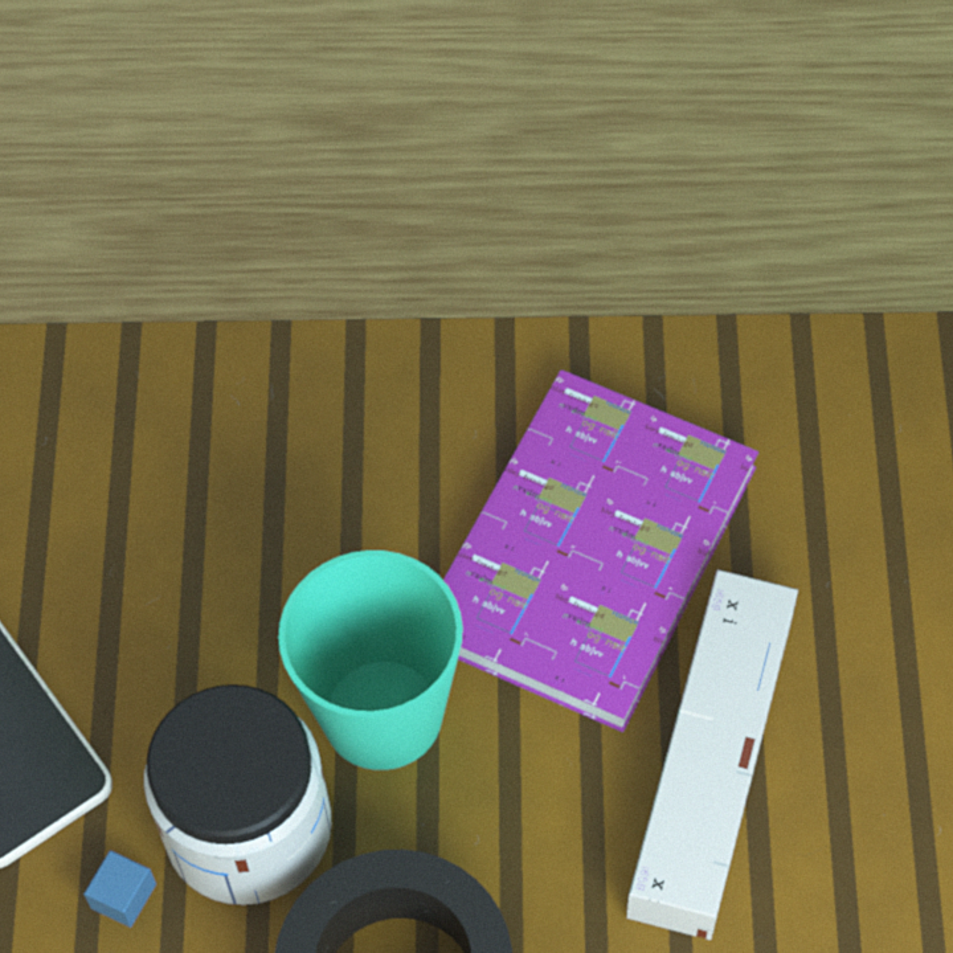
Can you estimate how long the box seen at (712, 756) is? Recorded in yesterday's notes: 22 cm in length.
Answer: Based on your figure, 22 cm.
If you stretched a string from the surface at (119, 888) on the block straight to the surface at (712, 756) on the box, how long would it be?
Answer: It comes to 35.2 cm.
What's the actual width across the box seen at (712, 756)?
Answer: 5.1 cm wide.
